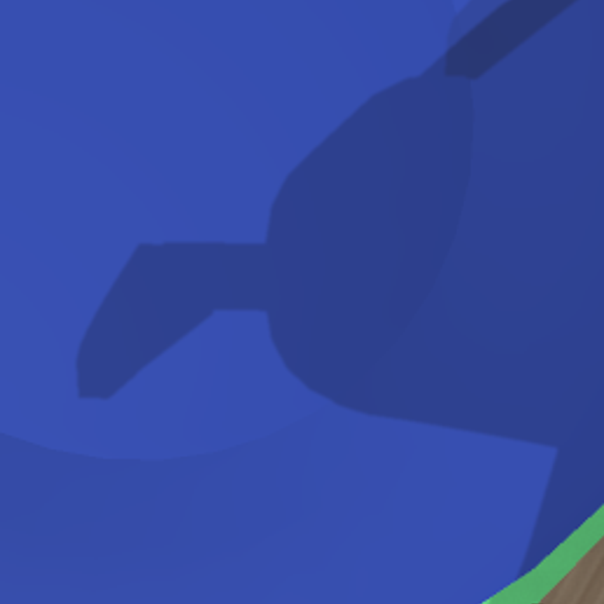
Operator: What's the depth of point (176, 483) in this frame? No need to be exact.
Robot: 25cm
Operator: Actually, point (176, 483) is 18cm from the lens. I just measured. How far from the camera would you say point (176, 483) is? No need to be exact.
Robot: 18cm
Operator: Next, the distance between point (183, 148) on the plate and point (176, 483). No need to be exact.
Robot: 6cm
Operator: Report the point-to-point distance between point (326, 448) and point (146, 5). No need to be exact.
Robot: 8cm
